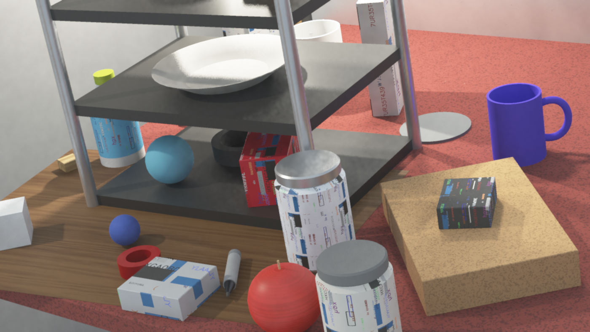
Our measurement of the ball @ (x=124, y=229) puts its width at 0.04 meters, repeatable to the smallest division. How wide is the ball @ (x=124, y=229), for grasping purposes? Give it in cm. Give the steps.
Physical size ≈ 4.0 cm, as given
So the width is 4.0 cm.
